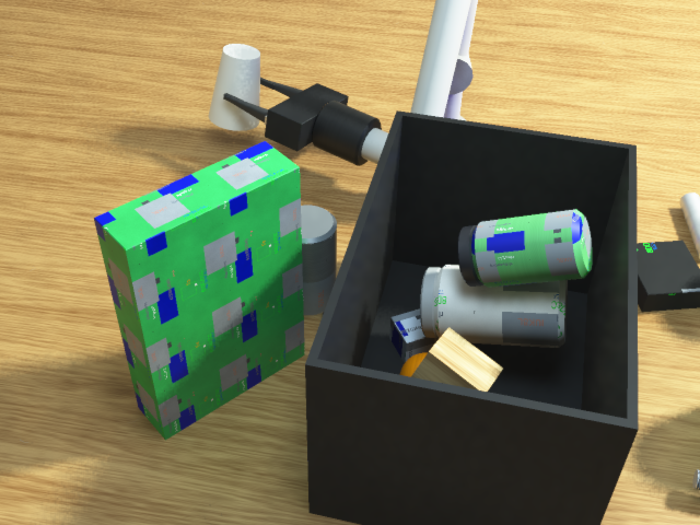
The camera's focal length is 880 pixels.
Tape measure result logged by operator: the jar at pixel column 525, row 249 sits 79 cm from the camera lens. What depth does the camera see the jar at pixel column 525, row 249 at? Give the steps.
Depth ≈ 79.0 cm (your figure)
No estimate is needed, so the answer is 79.0 cm.
